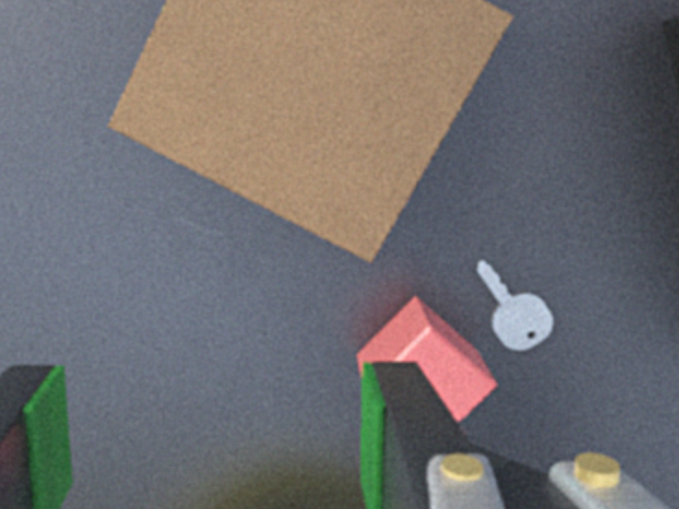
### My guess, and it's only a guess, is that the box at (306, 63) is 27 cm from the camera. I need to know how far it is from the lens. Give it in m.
0.28 meters

